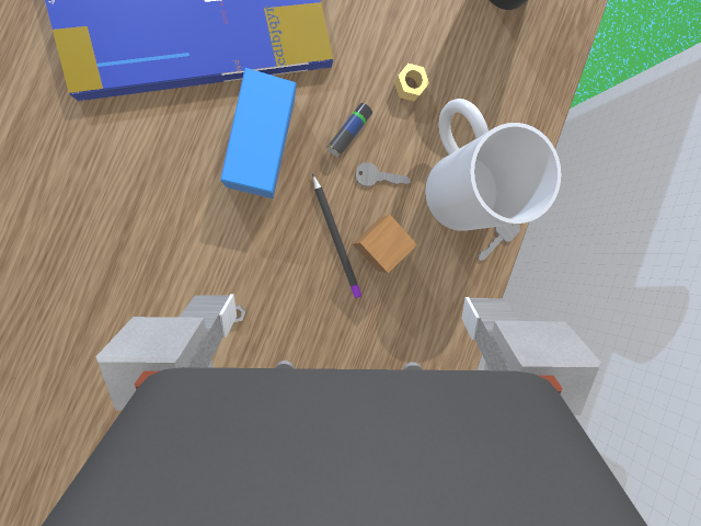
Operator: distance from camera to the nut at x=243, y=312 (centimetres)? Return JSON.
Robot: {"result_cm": 31.7}
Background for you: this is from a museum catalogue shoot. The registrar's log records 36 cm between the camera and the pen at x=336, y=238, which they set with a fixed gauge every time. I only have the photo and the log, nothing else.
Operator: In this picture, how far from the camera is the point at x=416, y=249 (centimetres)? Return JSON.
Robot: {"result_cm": 38.3}
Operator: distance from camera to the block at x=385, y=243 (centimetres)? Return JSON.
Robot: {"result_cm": 33.8}
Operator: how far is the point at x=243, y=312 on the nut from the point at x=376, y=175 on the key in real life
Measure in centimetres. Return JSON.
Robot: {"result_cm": 18.4}
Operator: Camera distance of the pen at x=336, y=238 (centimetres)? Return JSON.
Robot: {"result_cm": 36}
